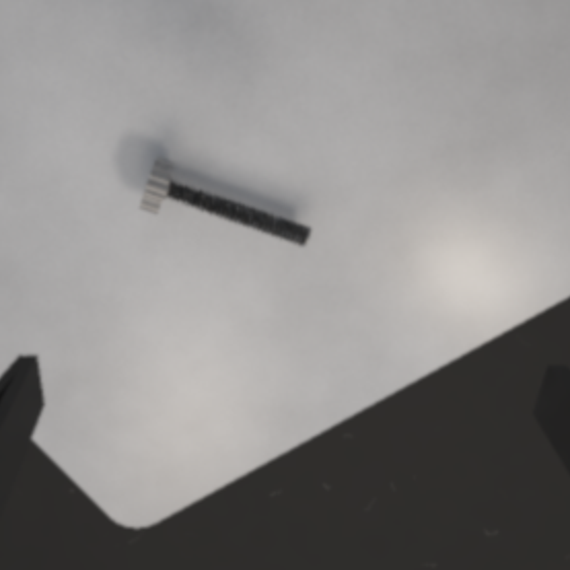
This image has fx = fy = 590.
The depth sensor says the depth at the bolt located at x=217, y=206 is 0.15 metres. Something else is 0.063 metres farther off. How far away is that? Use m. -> Going by the figure you gave, it's 0.213 metres.
